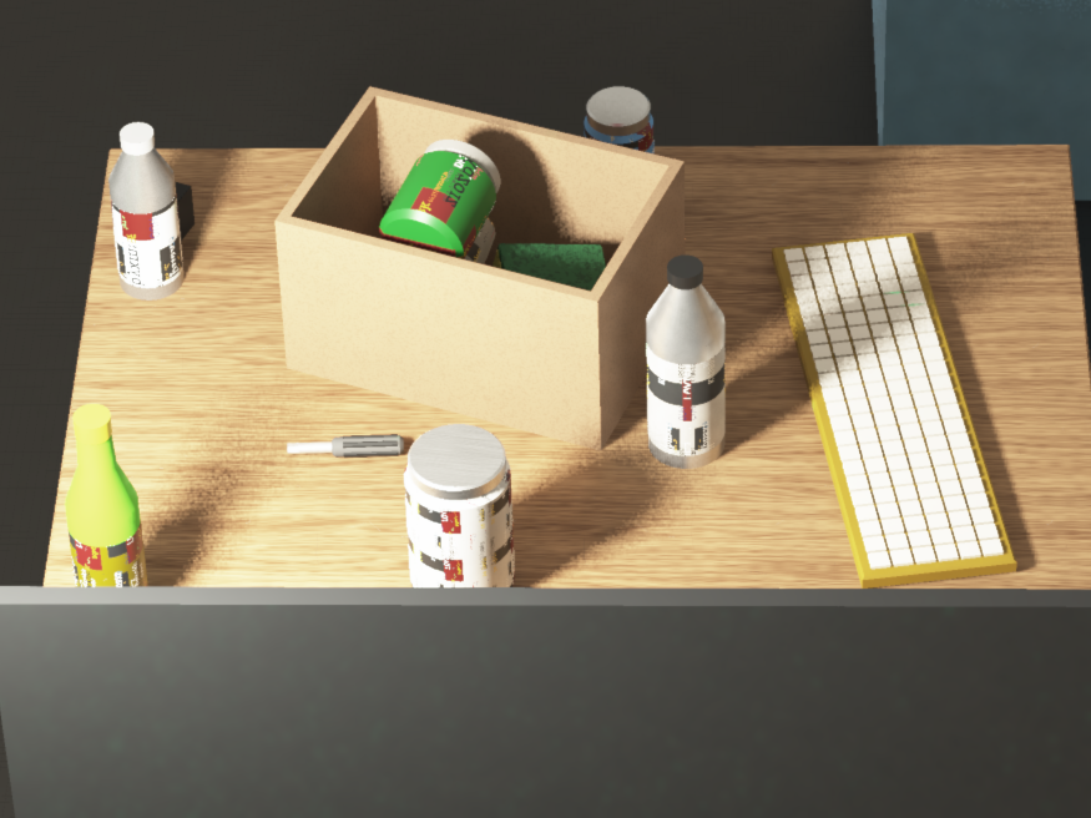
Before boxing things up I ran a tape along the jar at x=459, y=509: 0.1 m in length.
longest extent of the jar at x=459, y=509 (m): 0.1
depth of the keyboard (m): 3.04
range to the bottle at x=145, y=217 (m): 3.13
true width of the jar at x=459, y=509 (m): 0.06
